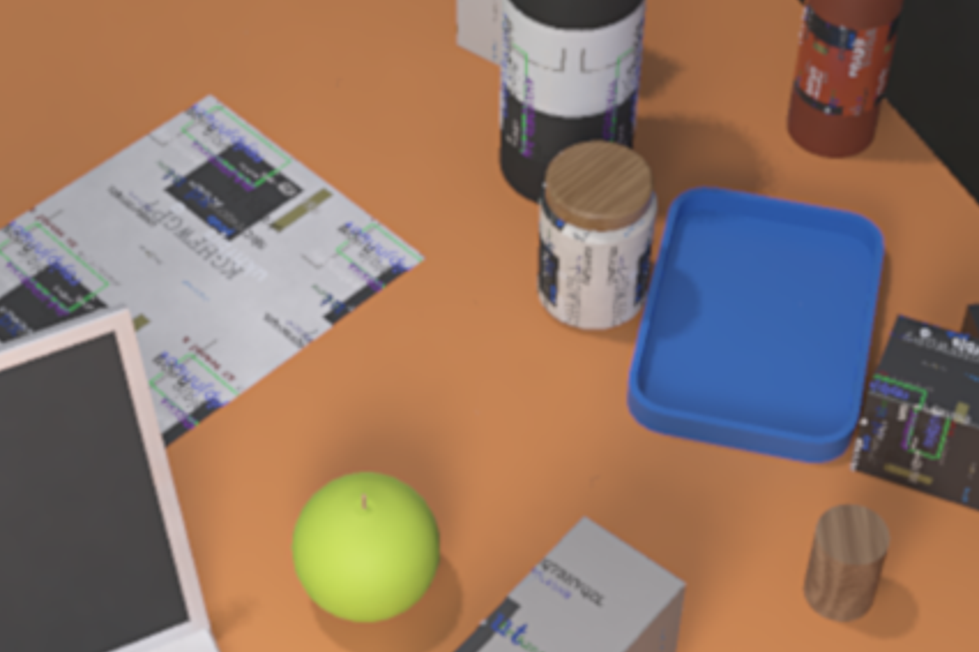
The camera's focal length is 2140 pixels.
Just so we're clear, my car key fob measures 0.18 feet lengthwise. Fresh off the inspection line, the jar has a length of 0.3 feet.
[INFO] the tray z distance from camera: 3.5 feet
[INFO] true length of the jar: 0.3 feet
